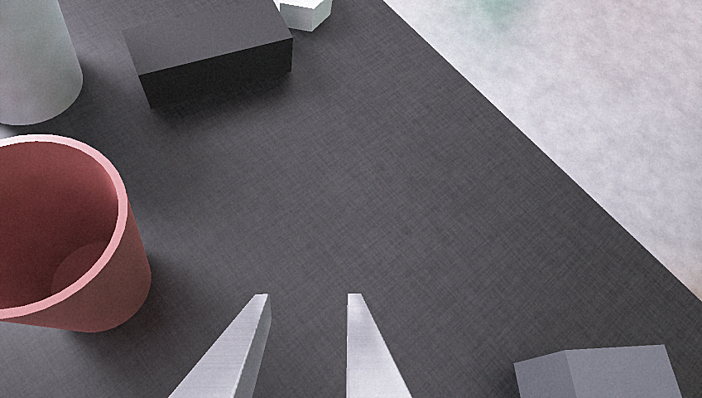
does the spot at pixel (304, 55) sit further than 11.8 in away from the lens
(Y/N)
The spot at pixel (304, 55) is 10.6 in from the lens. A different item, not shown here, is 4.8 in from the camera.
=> N
